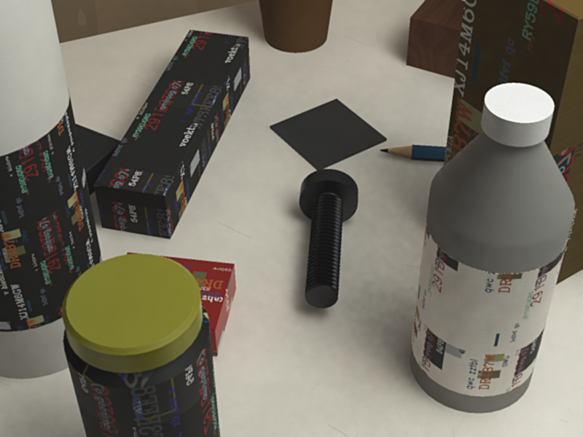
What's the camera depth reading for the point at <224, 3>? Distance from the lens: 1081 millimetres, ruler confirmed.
1081 millimetres
